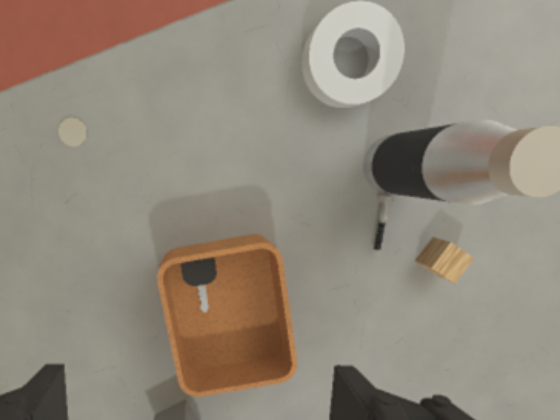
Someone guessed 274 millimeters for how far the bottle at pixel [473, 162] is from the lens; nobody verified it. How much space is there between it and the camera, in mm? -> Somewhere near 222 millimeters.
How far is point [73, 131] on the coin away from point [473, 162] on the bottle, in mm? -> It comes to 251 millimeters.
